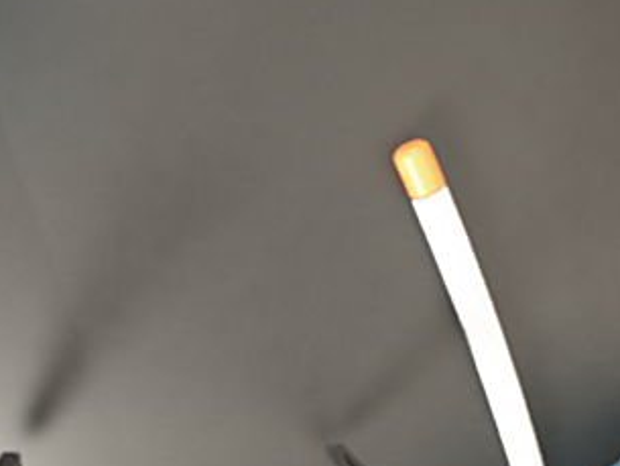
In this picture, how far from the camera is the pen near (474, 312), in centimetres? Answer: 14.6 centimetres.
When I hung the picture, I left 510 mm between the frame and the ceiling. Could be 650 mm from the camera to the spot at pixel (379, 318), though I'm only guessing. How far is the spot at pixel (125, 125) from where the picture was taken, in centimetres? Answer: 13.1 centimetres.
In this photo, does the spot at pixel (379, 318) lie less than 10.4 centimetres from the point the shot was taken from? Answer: No.
